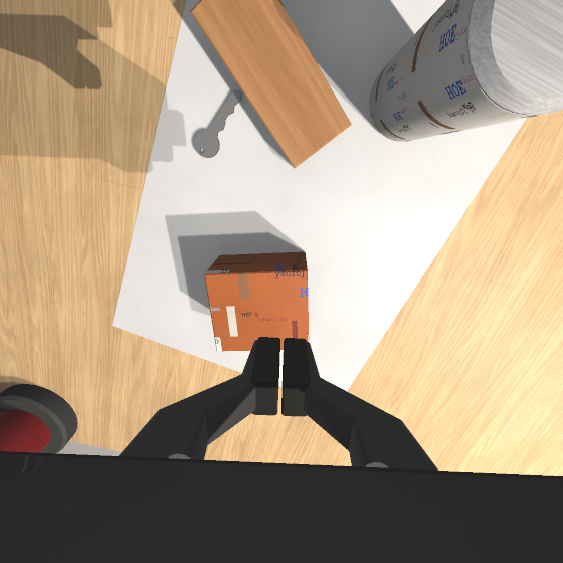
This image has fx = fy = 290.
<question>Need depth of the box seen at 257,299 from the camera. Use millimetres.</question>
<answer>215 mm</answer>
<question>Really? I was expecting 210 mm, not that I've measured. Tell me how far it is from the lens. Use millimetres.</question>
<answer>215 mm</answer>
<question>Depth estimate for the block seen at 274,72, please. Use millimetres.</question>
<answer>181 mm</answer>
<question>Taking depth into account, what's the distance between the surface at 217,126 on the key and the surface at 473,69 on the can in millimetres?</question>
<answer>170 mm</answer>
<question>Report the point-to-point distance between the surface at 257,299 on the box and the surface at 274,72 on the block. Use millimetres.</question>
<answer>146 mm</answer>
